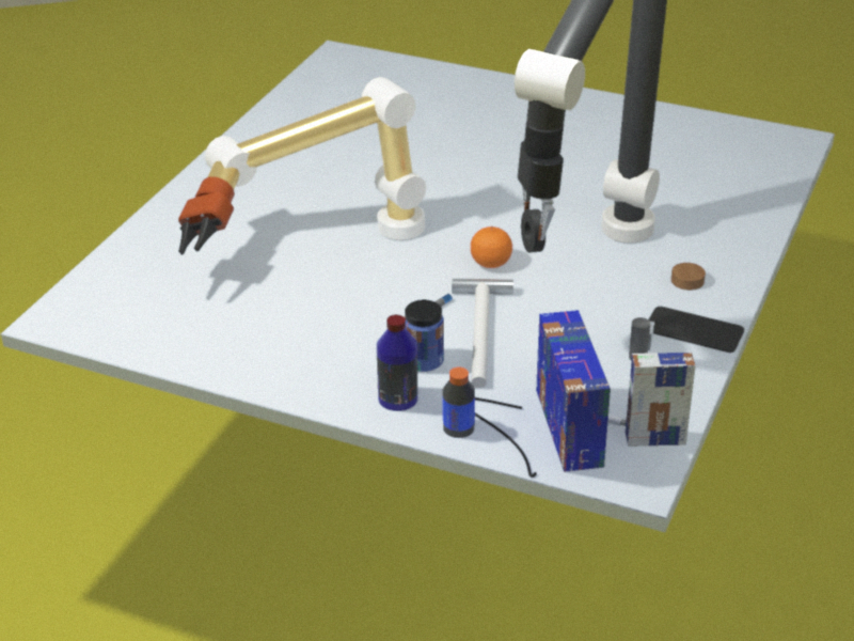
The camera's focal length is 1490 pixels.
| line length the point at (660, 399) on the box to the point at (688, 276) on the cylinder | 1.5 ft |
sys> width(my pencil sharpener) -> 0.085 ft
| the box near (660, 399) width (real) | 0.3 ft |
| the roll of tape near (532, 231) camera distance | 7.8 ft |
